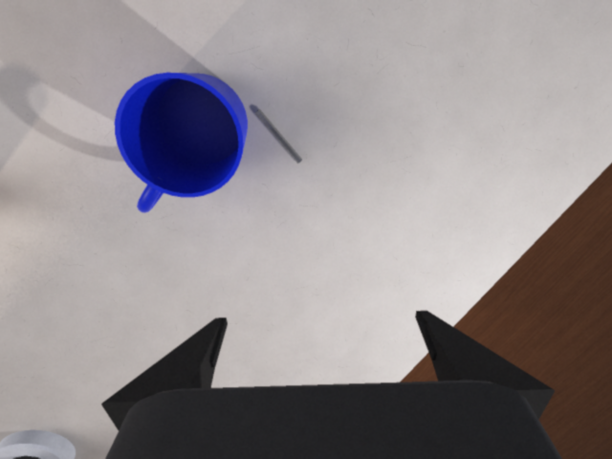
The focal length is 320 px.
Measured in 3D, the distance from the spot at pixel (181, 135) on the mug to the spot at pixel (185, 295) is 17.5 cm.
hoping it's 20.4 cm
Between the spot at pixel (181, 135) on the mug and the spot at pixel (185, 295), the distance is 17.5 cm.
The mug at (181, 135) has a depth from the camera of 28.2 cm.
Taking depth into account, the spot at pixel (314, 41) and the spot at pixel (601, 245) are 193.4 cm apart.
